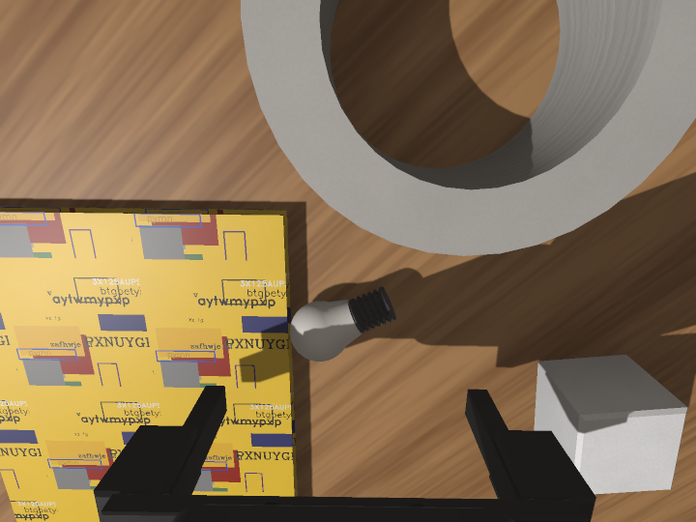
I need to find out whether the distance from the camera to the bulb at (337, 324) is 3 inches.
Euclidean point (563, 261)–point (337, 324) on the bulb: 4 inches
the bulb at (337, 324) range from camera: 6 inches
